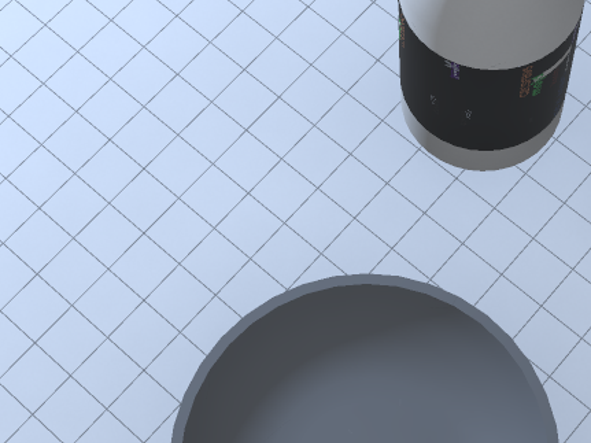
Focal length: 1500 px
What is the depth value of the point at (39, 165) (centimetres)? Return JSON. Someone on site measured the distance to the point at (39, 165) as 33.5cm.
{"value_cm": 33.5}
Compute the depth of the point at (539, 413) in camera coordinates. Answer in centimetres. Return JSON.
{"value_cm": 29.1}
